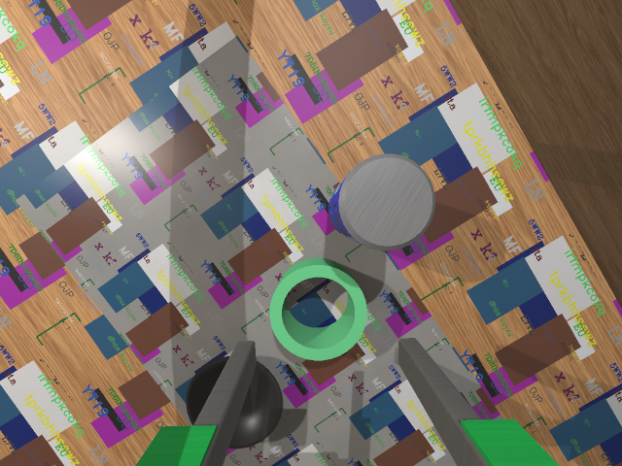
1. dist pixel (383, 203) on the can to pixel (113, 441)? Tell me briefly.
Close to 441 millimeters.
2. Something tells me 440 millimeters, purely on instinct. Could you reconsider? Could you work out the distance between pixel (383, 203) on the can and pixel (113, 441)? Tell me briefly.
Roughly 441 millimeters in a straight line.
